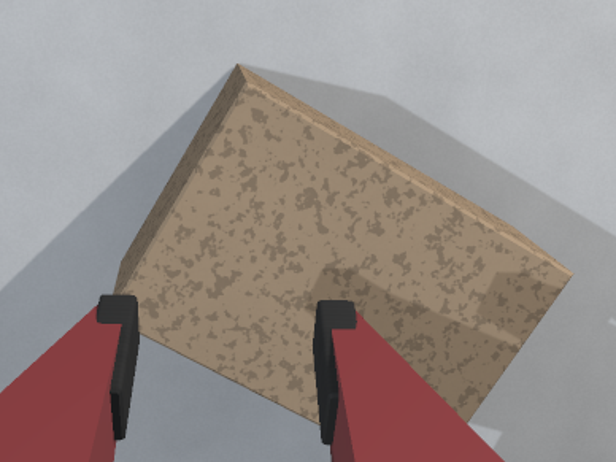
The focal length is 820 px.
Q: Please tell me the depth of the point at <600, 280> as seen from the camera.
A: ~24.8 cm
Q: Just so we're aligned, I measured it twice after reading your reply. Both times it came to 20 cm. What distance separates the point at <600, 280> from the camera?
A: 20 cm
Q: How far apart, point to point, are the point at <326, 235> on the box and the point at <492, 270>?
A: ~3.3 cm
